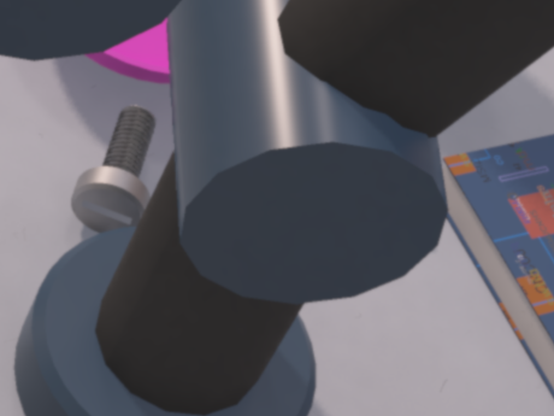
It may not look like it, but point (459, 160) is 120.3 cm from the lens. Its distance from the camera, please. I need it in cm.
120.3

